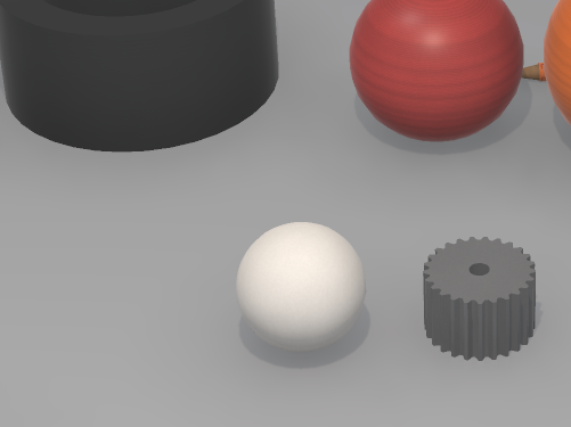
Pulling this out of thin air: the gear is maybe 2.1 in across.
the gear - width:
1.3 in
